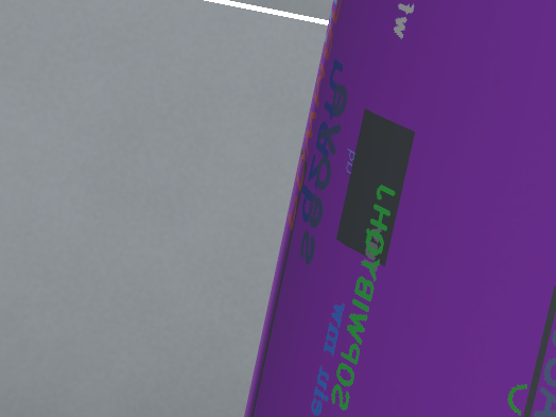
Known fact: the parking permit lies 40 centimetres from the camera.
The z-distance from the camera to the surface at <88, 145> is 35 centimetres.
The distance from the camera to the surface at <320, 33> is 34 centimetres.
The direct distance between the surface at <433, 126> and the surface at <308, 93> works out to 12 centimetres.
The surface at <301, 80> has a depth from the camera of 35 centimetres.
